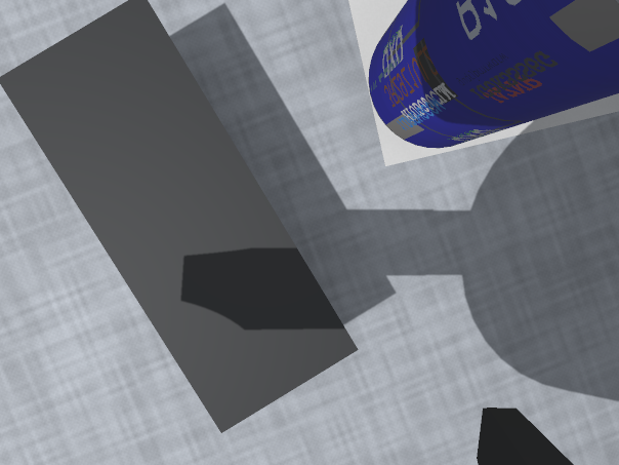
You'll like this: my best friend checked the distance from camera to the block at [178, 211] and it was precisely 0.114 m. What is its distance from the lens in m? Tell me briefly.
0.114 m from the camera.

